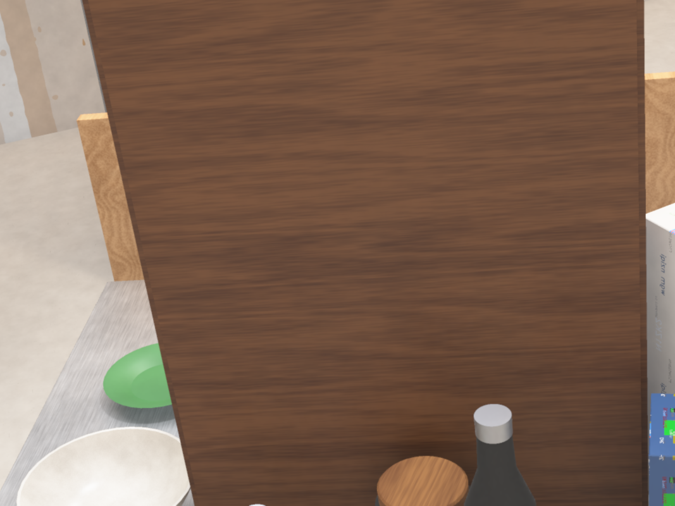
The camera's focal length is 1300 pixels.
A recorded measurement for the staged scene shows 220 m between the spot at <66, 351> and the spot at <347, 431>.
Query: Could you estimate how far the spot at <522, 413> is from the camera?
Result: 118.4 centimeters
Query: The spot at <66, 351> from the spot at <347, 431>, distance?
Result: I think there's been a mix-up: it looks like 216.6 centimeters, not 220 m.
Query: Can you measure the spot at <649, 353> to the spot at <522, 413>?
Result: 13 centimeters
